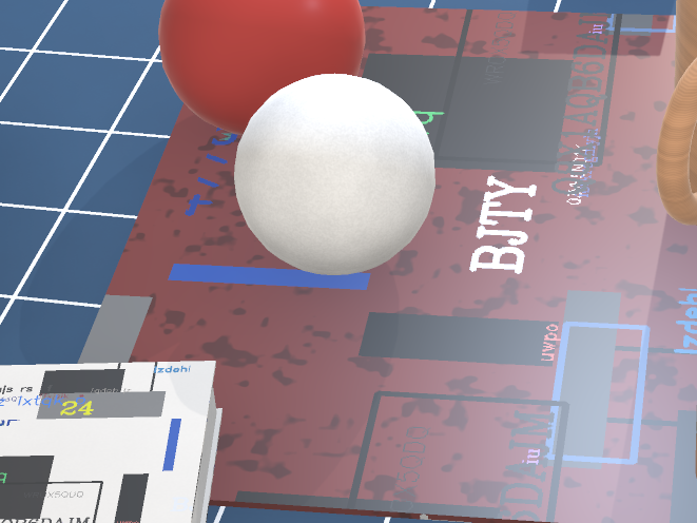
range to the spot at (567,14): 0.84 m
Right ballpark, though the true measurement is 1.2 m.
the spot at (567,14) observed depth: 1.2 m
